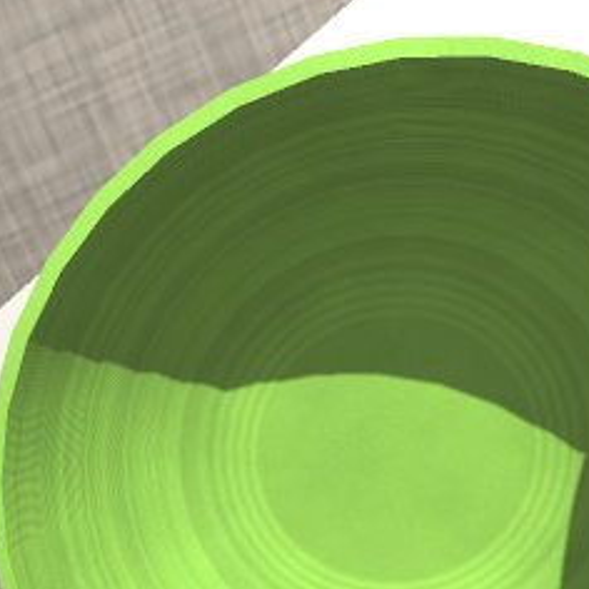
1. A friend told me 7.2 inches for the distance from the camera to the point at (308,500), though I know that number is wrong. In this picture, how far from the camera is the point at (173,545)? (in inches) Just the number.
6.3
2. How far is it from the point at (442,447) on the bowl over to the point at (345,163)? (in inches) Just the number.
2.8
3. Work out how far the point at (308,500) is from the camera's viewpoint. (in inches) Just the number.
6.6
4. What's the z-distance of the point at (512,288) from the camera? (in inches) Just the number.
6.4
